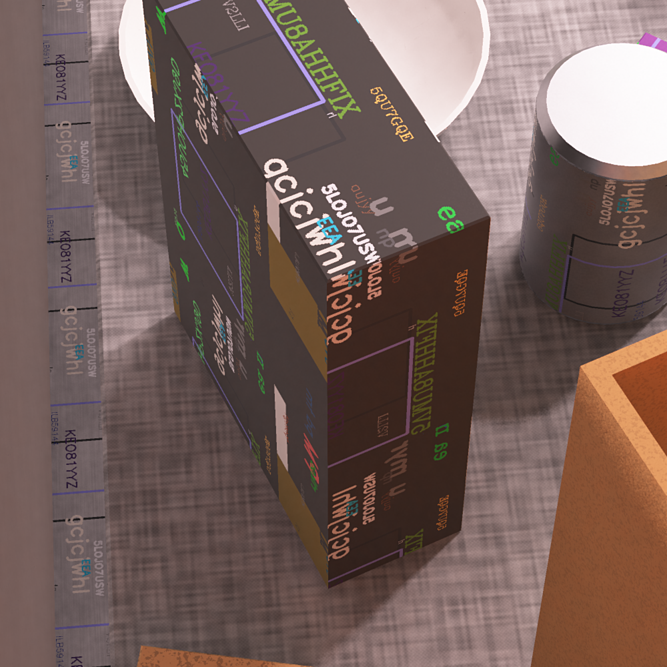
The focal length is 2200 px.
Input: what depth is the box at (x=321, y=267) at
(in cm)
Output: 72.8 cm
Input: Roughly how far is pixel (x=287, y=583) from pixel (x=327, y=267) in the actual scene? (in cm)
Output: 21.5 cm
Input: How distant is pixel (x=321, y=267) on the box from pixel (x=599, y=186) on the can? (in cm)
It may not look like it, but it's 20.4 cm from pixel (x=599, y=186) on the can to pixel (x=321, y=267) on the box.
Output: 20.4 cm
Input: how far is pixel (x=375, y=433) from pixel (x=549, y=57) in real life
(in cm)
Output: 31.3 cm
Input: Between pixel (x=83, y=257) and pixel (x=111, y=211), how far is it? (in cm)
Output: 117.2 cm
